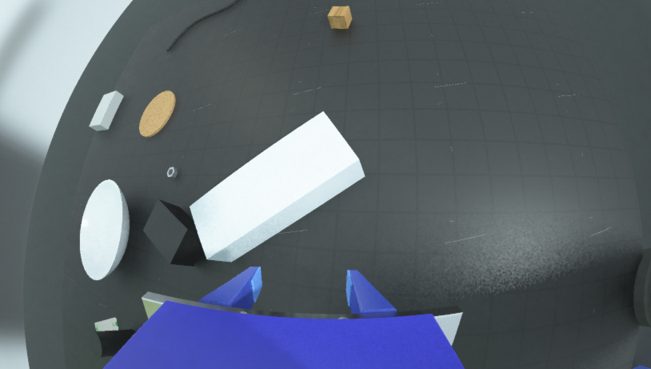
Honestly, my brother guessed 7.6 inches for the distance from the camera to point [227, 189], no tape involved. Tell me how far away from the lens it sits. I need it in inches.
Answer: 8.6 inches
